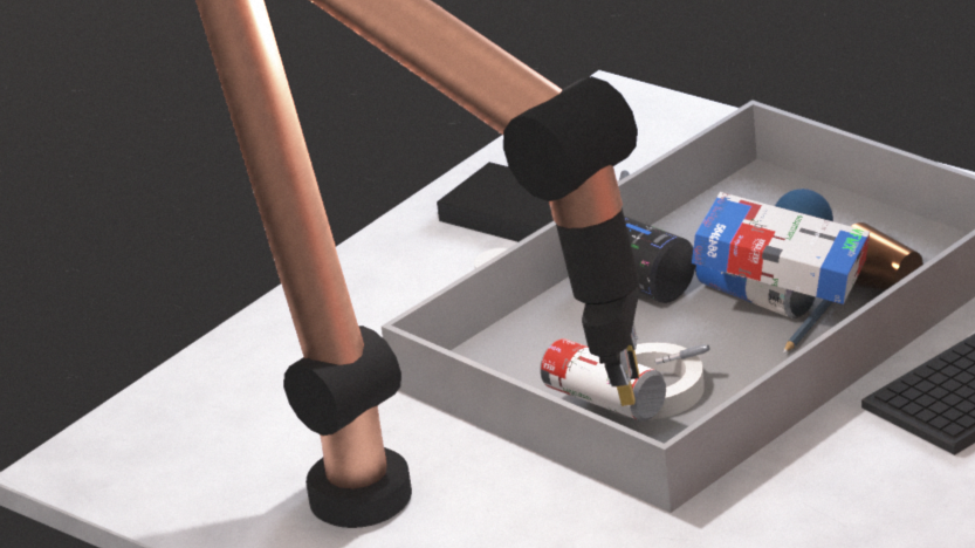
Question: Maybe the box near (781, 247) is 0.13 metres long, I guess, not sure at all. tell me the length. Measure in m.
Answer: 0.17 metres

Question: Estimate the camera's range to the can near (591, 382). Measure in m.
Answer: 3.23 metres

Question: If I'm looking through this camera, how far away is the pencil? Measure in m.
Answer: 3.38 metres

